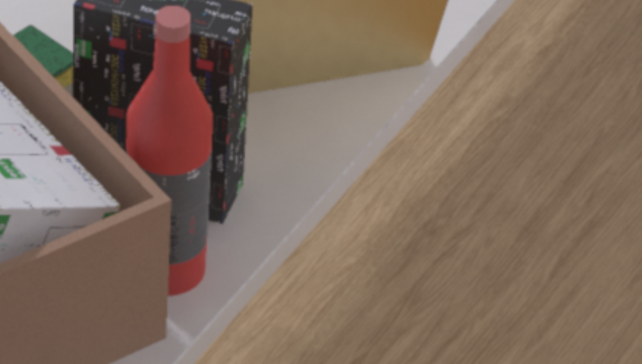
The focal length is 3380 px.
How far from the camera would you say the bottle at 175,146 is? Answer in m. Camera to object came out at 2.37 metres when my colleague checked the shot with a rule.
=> 2.37 metres
